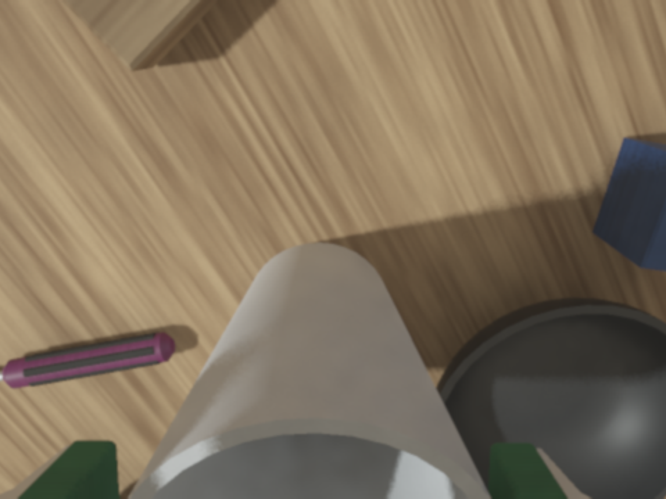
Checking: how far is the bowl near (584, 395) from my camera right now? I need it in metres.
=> It's 0.219 m away.
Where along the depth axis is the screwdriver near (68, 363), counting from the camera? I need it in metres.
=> About 0.202 m from the camera.
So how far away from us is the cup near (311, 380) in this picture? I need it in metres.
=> 0.102 m from the camera.
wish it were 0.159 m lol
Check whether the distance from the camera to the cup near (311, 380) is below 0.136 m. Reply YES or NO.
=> YES.
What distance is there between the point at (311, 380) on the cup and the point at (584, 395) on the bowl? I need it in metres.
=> Around 0.16 m, point to point.
